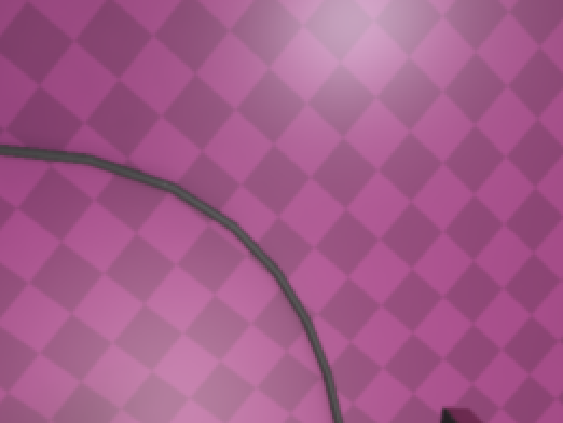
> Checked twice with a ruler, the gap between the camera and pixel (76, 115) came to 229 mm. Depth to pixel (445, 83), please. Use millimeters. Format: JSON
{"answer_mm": 274}
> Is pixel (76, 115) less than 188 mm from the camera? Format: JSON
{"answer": false}
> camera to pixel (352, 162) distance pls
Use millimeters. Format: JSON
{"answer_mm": 265}
